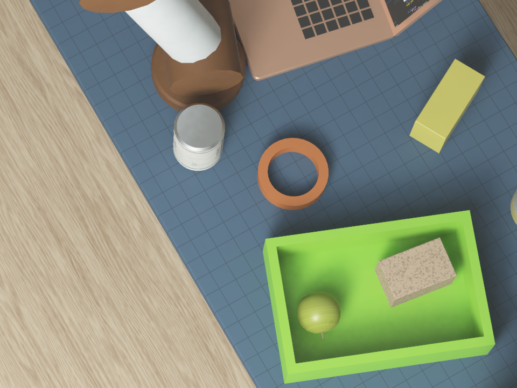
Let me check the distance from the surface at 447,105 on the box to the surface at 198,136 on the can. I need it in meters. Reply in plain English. As the crow flies, the surface at 447,105 on the box to the surface at 198,136 on the can is 0.37 m.
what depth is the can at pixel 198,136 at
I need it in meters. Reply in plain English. The camera is separated from the can at pixel 198,136 by 3.08 m.
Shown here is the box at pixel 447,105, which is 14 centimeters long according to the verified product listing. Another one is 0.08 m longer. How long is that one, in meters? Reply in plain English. That comes to 0.22 m.
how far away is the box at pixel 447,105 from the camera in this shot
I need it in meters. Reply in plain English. Measured from the camera, the box at pixel 447,105 is 3.33 m away.
